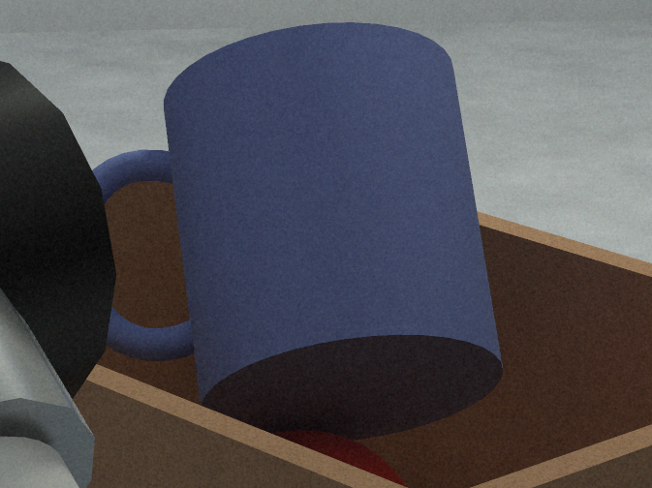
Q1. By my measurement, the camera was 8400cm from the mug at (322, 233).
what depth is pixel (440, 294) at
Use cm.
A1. 89.4cm

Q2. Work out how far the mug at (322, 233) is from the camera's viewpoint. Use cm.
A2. About 89.2cm, going by the photo. Is 8400cm a typo?

